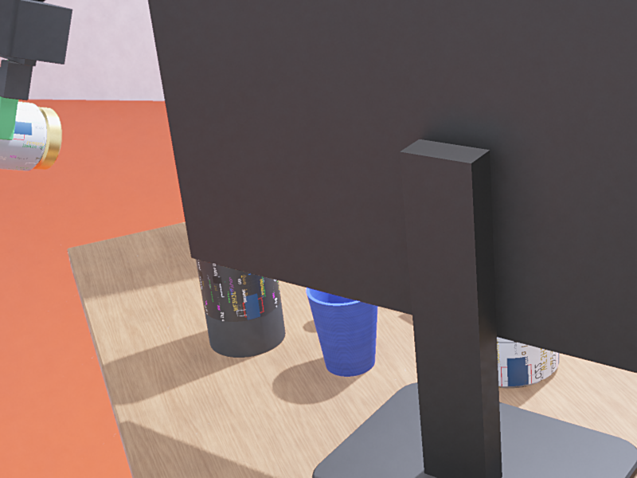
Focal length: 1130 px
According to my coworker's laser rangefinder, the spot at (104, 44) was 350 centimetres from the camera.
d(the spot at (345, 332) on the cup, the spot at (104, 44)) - 292 centimetres.
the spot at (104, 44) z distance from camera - 350 centimetres.
